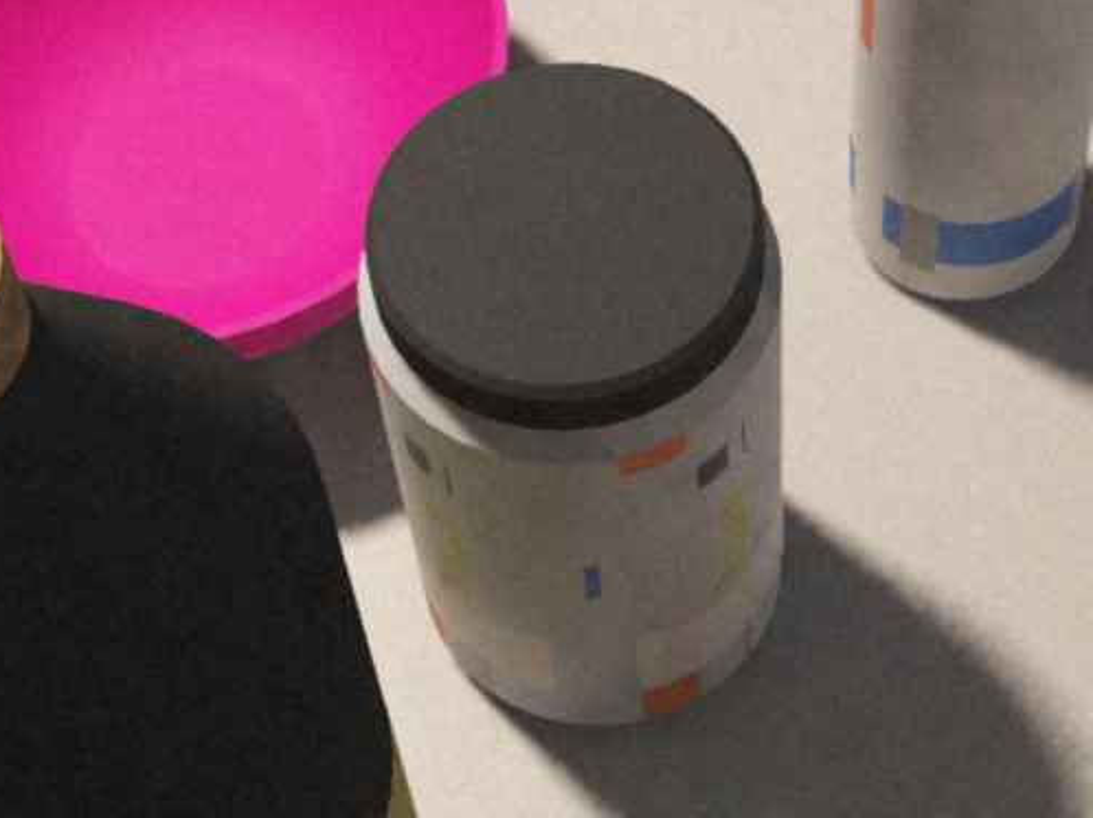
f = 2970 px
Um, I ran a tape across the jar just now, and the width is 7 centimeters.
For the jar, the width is 7 centimeters.
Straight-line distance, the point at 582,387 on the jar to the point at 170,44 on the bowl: 23 centimeters.
